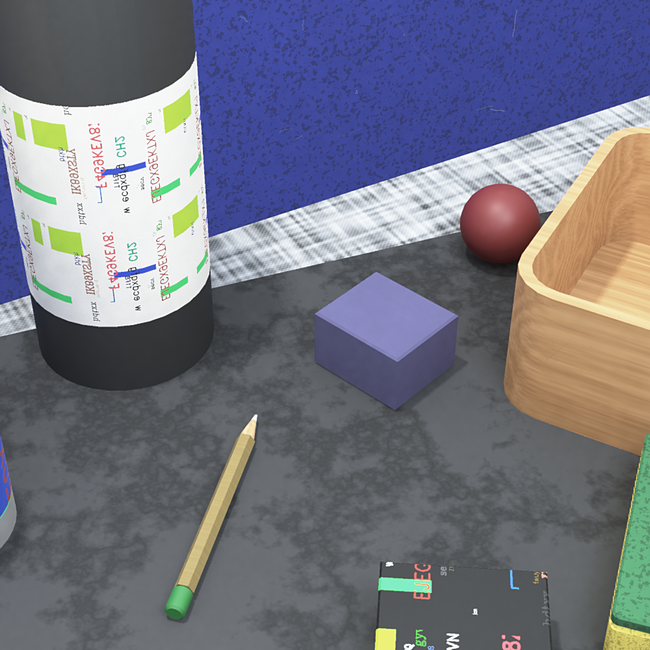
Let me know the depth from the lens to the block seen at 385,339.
Around 60.2 cm.

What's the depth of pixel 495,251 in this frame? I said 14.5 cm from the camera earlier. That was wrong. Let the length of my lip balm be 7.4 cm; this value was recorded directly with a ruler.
Around 67.9 cm.

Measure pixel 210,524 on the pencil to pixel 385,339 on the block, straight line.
Around 12.2 cm.

